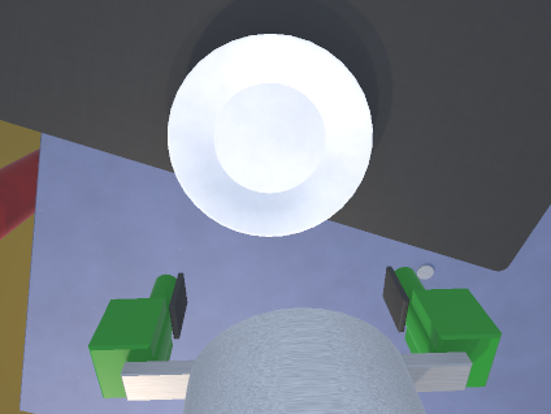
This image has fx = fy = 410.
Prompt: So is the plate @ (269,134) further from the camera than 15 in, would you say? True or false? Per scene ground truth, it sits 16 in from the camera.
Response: true

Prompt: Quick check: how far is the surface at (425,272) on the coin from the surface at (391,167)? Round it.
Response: roughly 5 in

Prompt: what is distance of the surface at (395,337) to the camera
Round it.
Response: roughly 20 in

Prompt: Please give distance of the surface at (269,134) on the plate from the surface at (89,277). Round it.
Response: roughly 11 in

